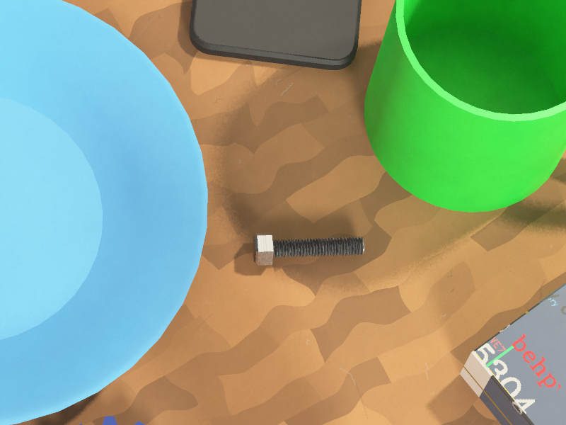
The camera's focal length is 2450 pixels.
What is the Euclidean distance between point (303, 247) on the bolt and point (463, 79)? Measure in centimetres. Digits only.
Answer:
11
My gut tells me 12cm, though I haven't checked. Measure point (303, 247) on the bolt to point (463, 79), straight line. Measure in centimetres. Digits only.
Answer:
11
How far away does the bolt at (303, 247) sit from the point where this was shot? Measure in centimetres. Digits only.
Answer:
101.7
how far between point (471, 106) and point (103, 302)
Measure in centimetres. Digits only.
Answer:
17.2
